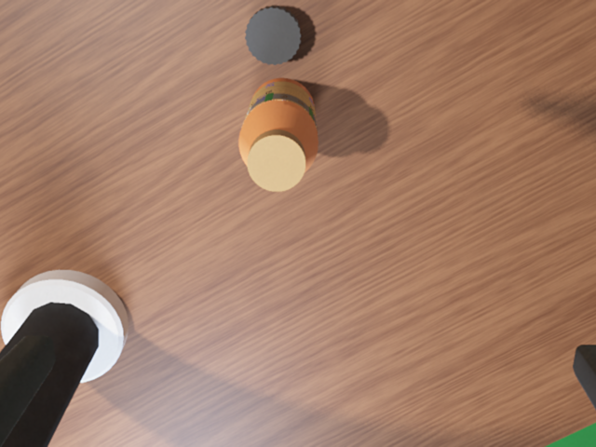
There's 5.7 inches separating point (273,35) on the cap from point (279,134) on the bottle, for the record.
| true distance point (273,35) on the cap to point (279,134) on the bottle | 5.7 inches |
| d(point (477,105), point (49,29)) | 14.9 inches |
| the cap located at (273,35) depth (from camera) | 21.4 inches |
